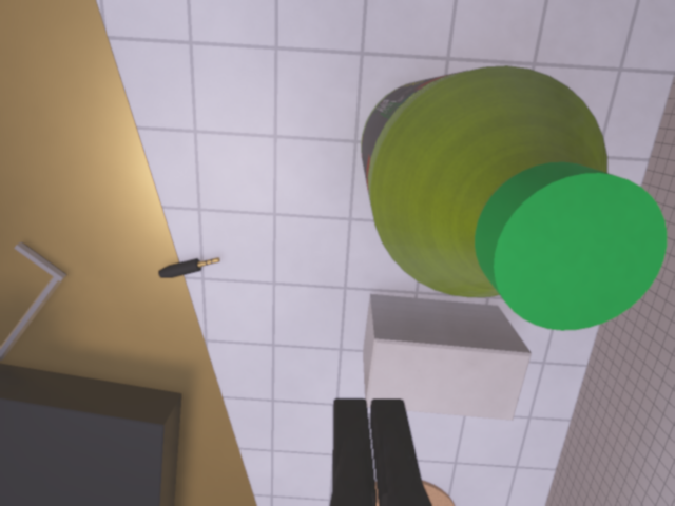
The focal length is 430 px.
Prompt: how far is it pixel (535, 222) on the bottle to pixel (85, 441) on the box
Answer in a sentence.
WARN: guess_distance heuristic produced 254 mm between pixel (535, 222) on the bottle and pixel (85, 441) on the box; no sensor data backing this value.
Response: The segment joining pixel (535, 222) on the bottle and pixel (85, 441) on the box has a length of 316 mm.

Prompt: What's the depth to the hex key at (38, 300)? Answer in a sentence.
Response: Seen from the camera, the hex key at (38, 300) lies at a depth of 281 mm.

